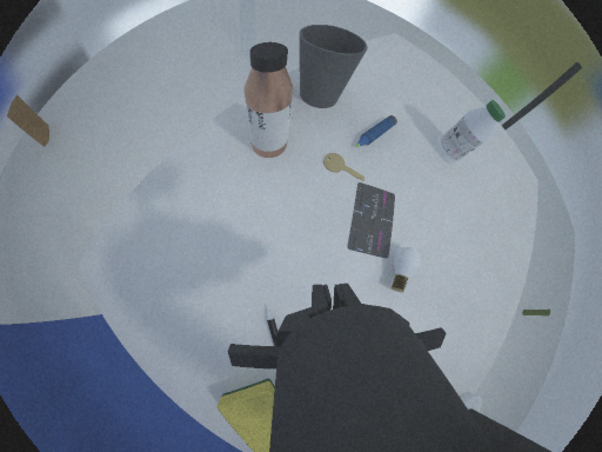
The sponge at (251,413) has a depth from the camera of 6.1 inches.
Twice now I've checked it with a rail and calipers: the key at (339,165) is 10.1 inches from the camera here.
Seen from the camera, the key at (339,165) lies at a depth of 10.1 inches.
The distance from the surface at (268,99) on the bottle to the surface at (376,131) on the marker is 6.6 inches.
